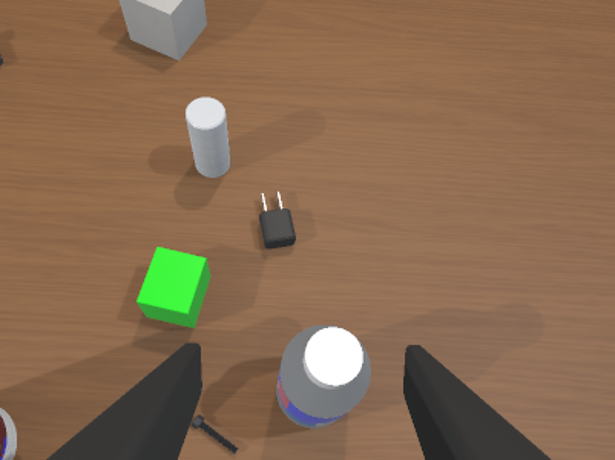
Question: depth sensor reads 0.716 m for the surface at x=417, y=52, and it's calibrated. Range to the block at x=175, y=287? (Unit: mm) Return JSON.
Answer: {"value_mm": 486}

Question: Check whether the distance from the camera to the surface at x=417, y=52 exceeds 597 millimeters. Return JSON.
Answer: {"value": true}

